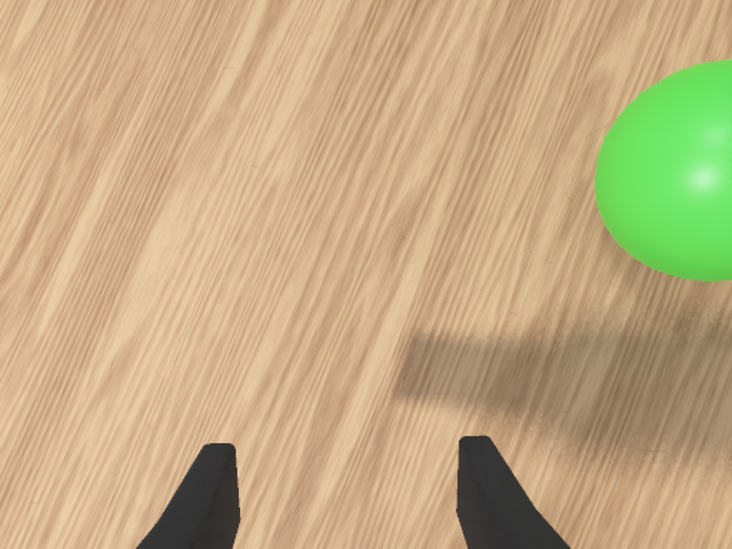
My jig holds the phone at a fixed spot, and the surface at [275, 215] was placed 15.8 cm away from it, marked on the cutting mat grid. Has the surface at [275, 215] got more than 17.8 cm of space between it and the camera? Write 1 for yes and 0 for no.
0

